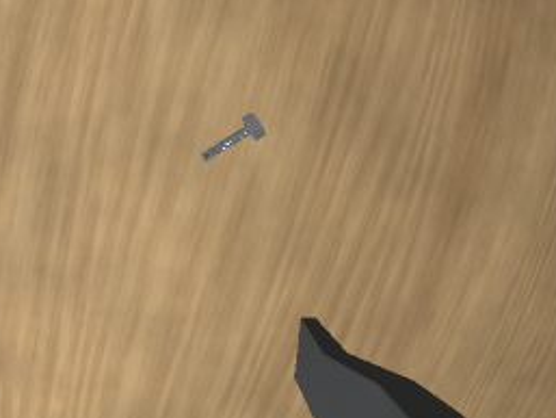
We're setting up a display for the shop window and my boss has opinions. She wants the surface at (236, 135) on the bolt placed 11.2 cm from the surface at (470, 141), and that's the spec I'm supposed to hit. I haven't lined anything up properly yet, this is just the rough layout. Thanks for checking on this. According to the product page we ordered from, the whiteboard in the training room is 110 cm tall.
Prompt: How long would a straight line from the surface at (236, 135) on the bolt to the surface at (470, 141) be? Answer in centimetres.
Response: roughly 15.5 cm

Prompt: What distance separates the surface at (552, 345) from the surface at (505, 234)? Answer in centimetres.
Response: 12.8 cm

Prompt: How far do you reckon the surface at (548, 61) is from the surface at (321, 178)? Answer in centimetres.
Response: Estimated: 19.7 cm.

